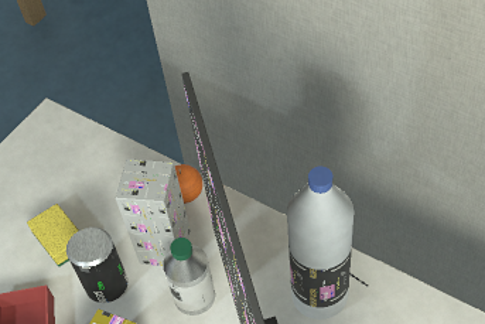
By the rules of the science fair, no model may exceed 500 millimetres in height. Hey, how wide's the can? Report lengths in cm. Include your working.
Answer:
Distance from the camera ≈ 115.4 cm
Edges: (77, 275), (117, 255)
Size in pixels = √((117 − 77)² + (275 − 255)²) = 45 px
Focal length ≈ 800 px
Physical size = distance from the camera × size in pixels ÷ focal length = 115.4 × 45 ÷ 800 = 6.5 cm
